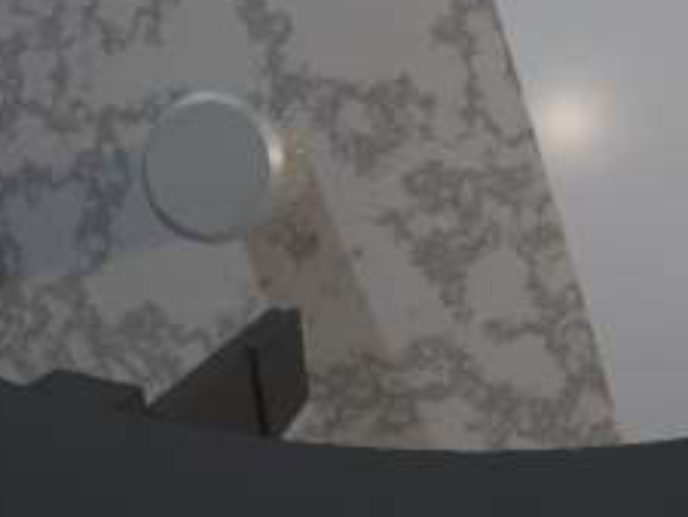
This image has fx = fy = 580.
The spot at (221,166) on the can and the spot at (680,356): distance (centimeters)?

I'd say 112.2 cm.

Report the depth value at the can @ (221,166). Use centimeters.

19.5 cm.

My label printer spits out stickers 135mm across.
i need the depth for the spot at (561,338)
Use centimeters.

34.1 cm.

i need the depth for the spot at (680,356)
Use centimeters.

The camera is 103.1 cm from the spot at (680,356).

